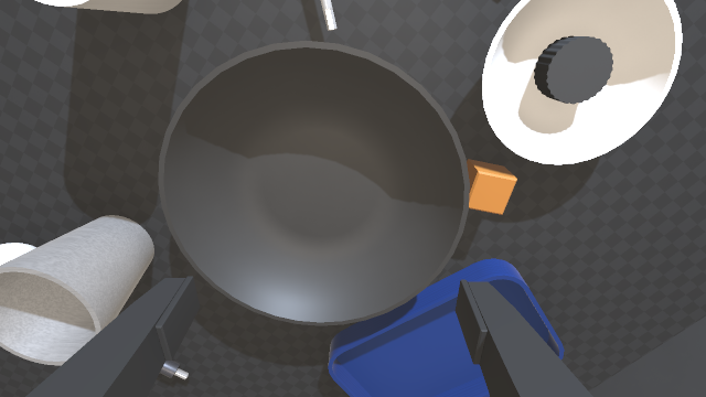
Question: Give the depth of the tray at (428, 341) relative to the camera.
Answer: 0.292 metres

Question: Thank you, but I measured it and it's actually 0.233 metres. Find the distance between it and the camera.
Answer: 0.233 metres

